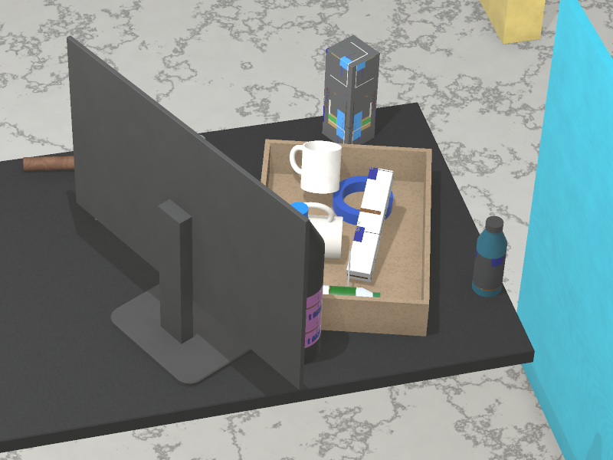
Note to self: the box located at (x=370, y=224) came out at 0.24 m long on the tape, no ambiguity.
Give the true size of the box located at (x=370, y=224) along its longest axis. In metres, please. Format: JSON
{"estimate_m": 0.24}

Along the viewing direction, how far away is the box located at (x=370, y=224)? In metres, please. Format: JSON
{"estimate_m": 4.24}

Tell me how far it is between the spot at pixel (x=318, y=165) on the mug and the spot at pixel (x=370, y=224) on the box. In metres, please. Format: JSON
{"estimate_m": 0.19}

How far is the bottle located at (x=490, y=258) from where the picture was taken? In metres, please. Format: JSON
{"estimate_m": 4.15}

